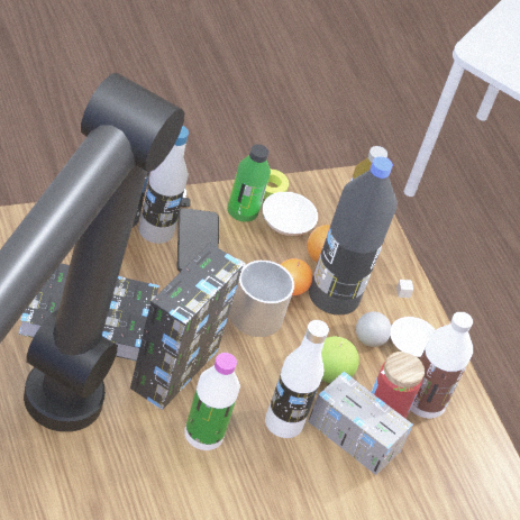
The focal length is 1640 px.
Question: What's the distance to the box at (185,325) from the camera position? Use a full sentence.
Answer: The box at (185,325) is at a depth of 2.35 meters.

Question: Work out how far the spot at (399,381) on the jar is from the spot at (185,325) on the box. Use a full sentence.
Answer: Measured in 3D, the distance from the spot at (399,381) on the jar to the spot at (185,325) on the box is 0.35 meters.

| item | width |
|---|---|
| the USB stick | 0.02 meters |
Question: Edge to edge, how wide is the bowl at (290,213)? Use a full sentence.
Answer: The bowl at (290,213) measures 0.09 meters across.

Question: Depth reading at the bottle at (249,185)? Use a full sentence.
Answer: The distance from the camera to the bottle at (249,185) is 2.72 meters.

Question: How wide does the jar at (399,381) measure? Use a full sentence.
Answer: Width-wise, the jar at (399,381) comes in at 0.06 meters.

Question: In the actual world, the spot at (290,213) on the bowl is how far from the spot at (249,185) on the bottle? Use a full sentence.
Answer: The segment joining the spot at (290,213) on the bowl and the spot at (249,185) on the bottle has a length of 0.12 meters.

